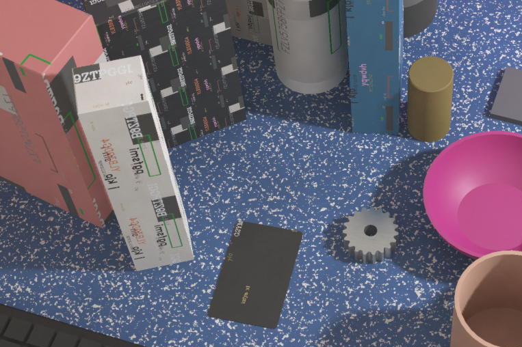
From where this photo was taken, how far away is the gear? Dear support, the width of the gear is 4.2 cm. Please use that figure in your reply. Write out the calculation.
True size = 4.2 cm (your figure)
Endpoints: (343, 235), (398, 235)
Apparent size = 398 - 343 = 55 px
Focal length ≈ 1230 px
Distance = focal length * true size / apparent size = 1230 * 4.2 / 55 = 93.9 cm
